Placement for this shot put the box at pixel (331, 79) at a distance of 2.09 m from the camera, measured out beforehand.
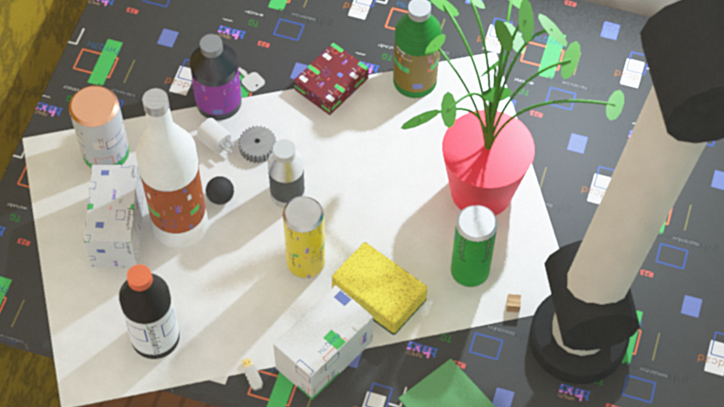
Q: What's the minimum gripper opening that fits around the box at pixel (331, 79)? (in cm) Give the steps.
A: Depth = 209.0 cm (your figure)
Endpoints: (309, 100), (353, 57)
Span in pixels = sqrt((353 - 309)**2 + (100 - 57)**2) = 62 px
Focal length ~ 1540 px
Actual span = depth * span in pixels / focal length = 209.0 * 62 / 1540 = 8.4 cm
